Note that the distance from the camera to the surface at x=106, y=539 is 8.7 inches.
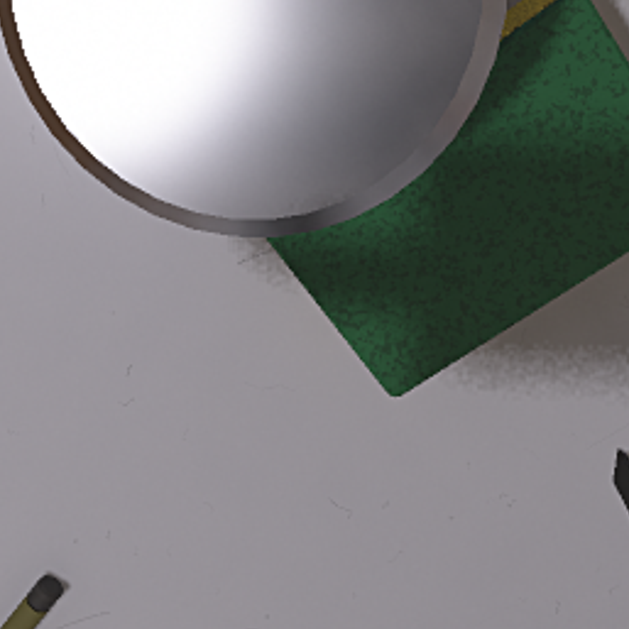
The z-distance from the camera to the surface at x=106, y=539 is 8.7 inches.
